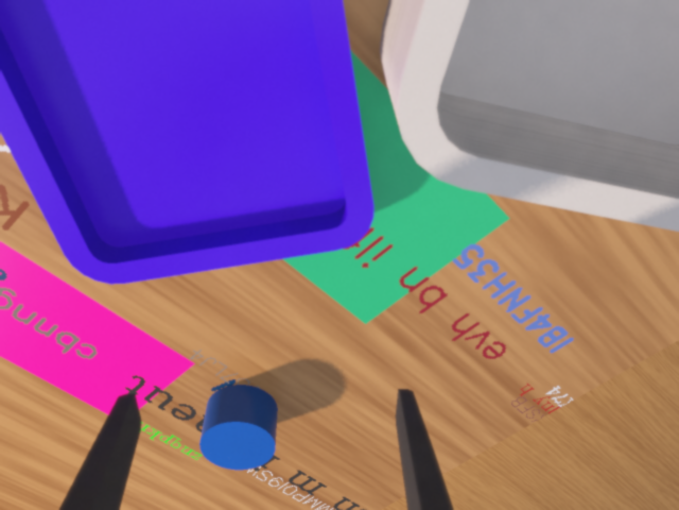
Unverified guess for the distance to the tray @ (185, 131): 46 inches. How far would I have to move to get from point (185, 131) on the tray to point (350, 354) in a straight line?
About 3.7 inches.
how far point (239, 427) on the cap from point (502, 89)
About 5.3 inches.
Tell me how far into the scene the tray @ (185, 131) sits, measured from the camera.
About 6.2 inches.
